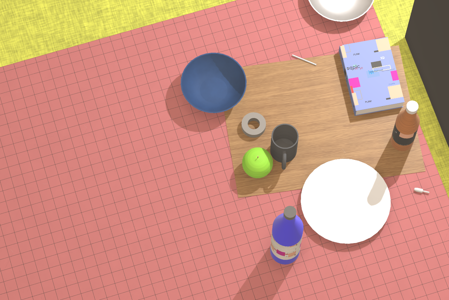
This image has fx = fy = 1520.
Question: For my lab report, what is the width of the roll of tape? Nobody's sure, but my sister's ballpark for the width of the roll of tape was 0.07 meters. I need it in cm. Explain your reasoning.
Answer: Depth ≈ 398.2 cm
Edges: (241, 125), (265, 125)
Apparent size = 265 − 241 = 24 px
True size = depth × apparent size ÷ focal length = 398.2 × 24 ÷ 1520 = 6.3 cm
